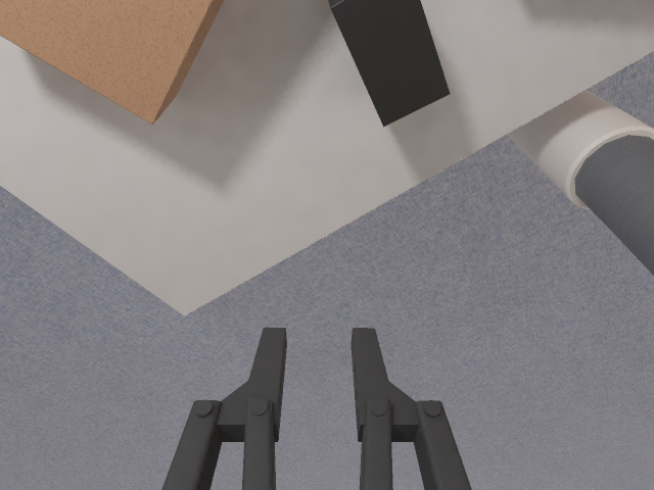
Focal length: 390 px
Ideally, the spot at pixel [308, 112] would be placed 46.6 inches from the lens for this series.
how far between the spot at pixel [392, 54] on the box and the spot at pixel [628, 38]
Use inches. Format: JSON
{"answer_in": 8.6}

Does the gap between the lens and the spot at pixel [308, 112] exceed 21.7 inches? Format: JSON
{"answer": false}

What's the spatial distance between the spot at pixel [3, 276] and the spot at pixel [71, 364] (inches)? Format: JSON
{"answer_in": 20}

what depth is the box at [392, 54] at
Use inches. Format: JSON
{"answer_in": 10.1}

